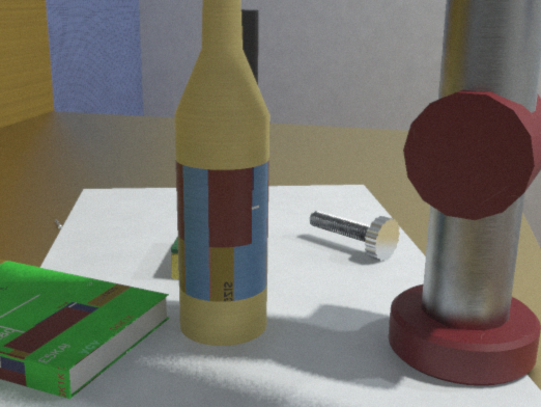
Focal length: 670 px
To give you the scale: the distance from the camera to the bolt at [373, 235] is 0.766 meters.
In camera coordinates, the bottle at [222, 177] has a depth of 0.549 meters.
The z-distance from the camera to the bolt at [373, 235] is 0.766 meters.
